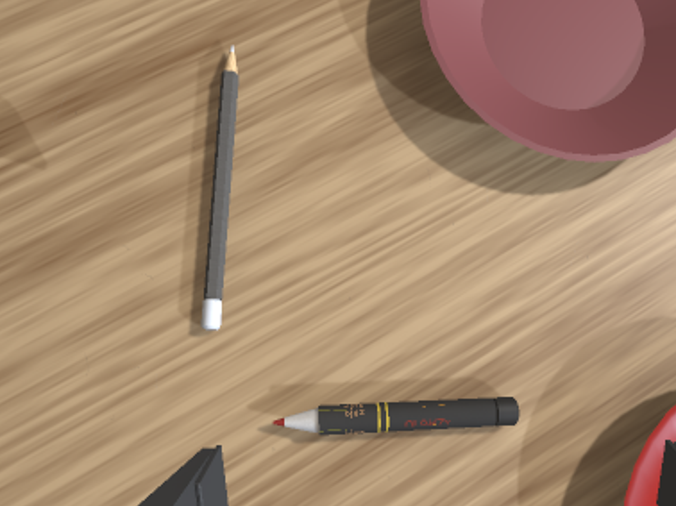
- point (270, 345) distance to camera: 0.239 meters.
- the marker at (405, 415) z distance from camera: 0.223 meters.
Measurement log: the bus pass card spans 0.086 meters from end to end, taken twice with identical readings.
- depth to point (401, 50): 0.271 meters.
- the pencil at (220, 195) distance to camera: 0.246 meters.
